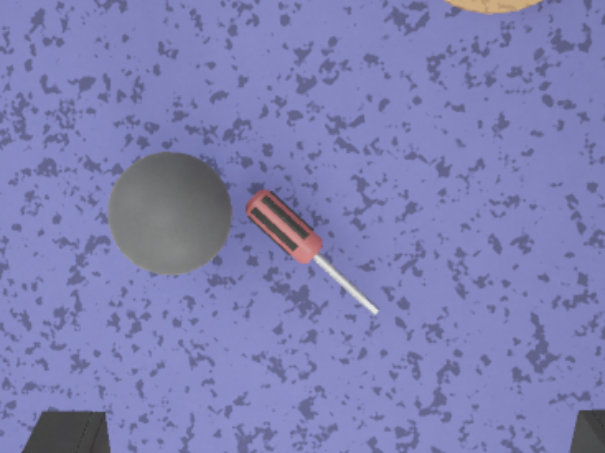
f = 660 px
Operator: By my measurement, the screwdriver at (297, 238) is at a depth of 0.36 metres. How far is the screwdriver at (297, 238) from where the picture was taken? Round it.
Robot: 0.36 metres
